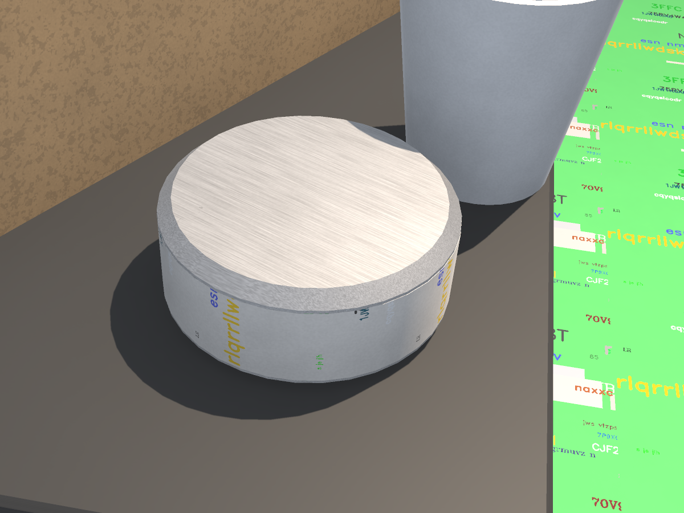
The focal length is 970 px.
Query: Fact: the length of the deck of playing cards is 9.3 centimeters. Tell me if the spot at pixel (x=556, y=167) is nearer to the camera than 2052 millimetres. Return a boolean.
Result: True
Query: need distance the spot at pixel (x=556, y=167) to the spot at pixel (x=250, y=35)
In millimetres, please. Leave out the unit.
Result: 1323
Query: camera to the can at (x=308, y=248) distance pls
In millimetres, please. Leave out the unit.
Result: 253
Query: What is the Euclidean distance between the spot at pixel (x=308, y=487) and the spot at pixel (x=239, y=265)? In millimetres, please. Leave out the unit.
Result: 58
